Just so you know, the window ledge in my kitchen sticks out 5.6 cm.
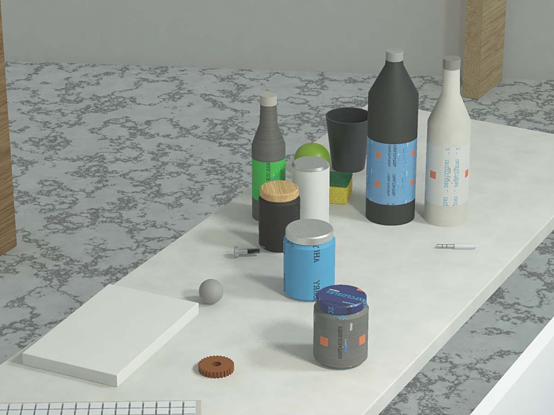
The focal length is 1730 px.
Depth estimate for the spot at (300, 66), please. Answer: 624 cm
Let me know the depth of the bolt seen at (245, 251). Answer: 294 cm
